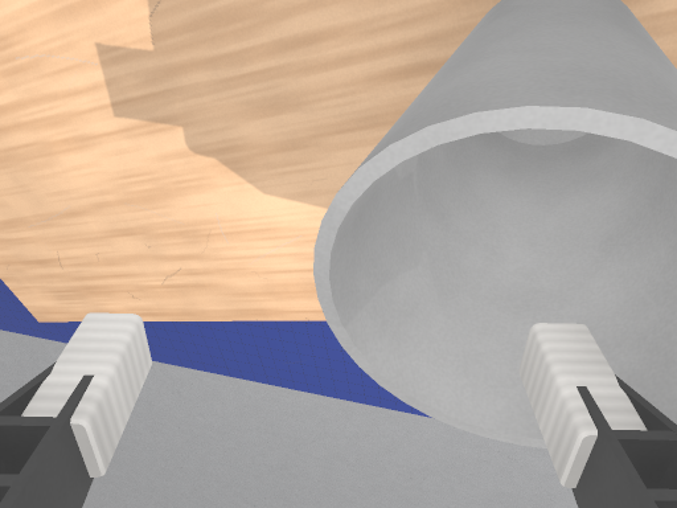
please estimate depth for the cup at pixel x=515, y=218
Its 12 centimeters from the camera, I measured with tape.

12 centimeters

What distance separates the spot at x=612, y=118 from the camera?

5 centimeters

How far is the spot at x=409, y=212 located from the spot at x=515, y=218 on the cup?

3.1 centimeters

